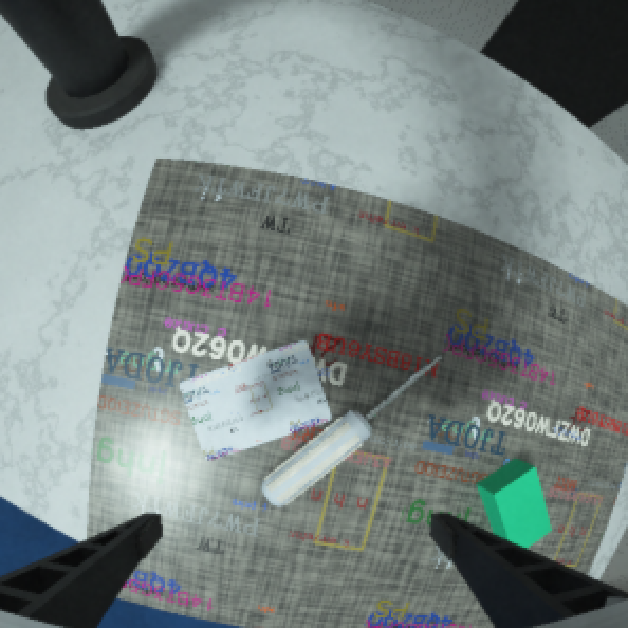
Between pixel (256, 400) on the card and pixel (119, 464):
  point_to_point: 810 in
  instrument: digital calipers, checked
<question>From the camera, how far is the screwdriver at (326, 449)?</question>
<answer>8.7 in.</answer>
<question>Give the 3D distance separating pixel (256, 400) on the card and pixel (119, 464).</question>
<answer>810 in can't be right. It looks like about 4.1 in.</answer>
